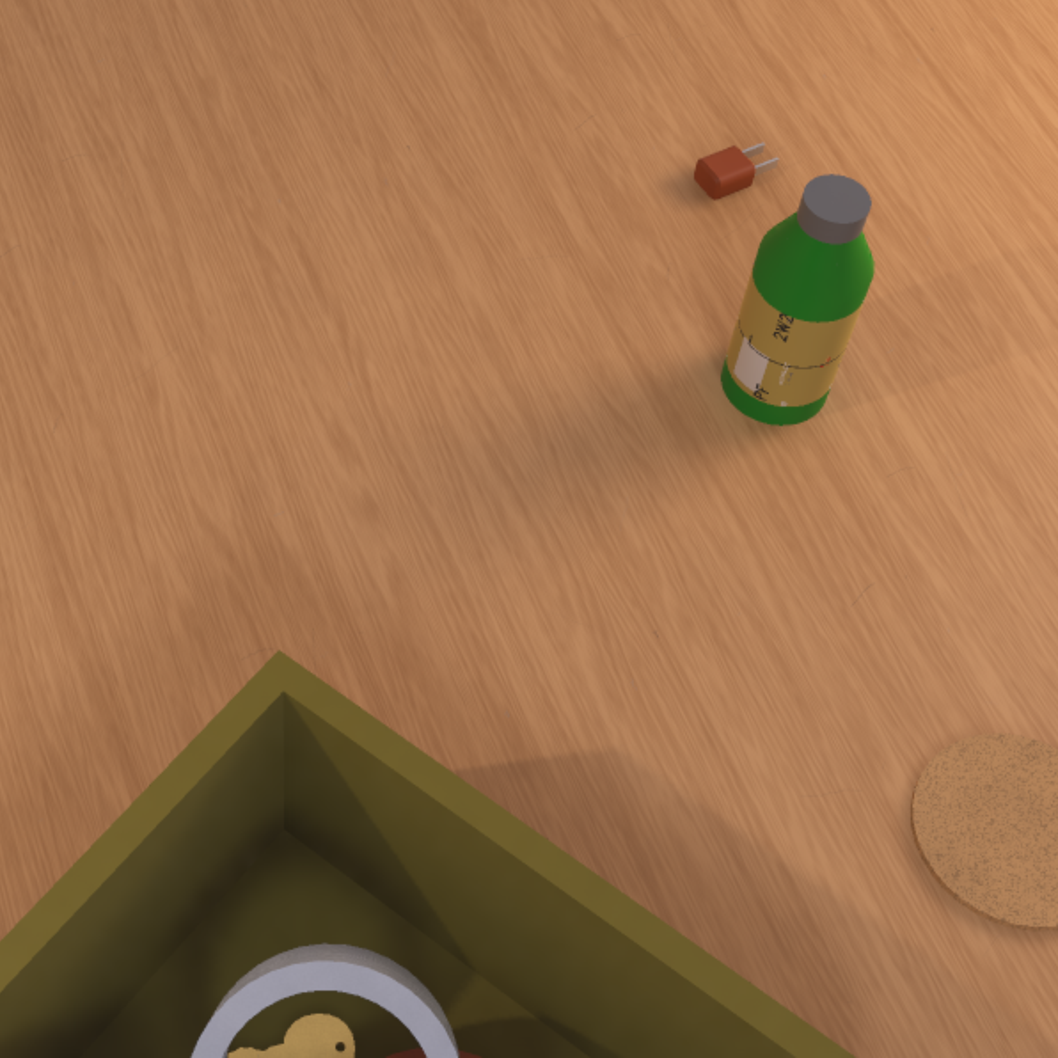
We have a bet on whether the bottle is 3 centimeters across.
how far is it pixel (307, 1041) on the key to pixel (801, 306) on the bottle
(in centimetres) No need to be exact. ~39 centimeters
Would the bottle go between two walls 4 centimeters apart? No
